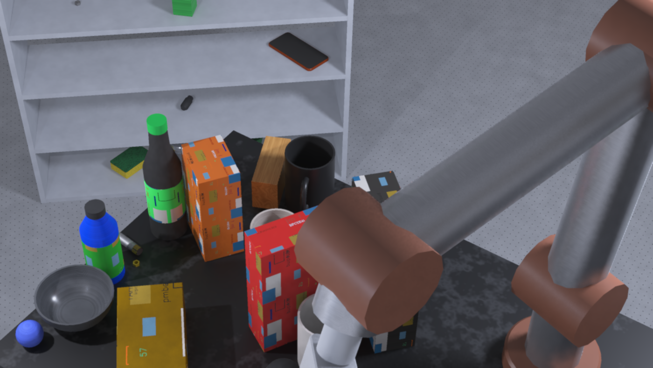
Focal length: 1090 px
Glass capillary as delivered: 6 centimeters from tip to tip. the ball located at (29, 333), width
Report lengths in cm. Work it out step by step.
Distance from the camera: about 158.9 cm
Endpoints: (16, 337), (43, 330)
Size in pixels = sqrt((43 - 16)^2 + (337 - 330)^2) = 28 px
Real size = distance from the camera * size in pixels / focal length = 158.9 * 28 / 1090 = 4.1 cm
